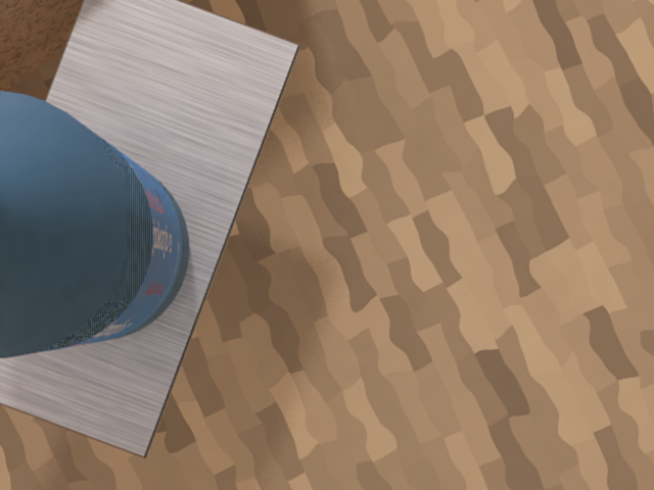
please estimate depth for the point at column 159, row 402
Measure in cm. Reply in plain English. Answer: Its depth is about 73 cm.
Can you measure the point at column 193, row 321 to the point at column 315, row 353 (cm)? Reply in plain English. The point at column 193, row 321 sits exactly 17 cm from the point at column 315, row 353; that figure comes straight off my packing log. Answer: 17 cm
